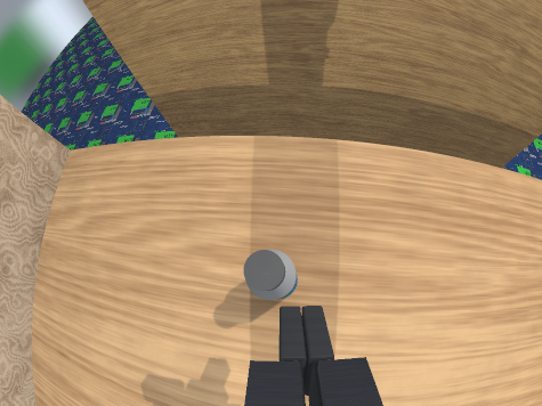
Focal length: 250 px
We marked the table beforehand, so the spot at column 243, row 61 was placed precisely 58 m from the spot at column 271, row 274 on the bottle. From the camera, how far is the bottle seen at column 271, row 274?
18cm
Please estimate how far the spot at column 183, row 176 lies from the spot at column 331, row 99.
50cm
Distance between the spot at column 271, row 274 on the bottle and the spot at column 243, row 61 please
Roughly 58cm. The 58 m figure must have the wrong number or unit.
